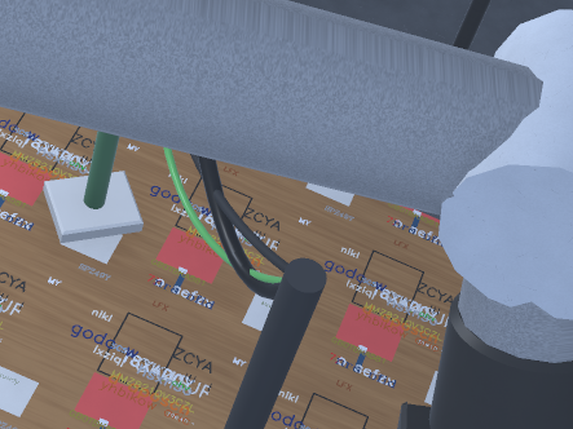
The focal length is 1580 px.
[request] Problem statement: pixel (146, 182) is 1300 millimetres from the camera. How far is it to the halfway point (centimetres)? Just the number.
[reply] 65
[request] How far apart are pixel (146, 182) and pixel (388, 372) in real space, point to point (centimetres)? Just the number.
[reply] 25.4
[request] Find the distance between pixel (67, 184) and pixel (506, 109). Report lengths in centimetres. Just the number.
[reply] 75.7
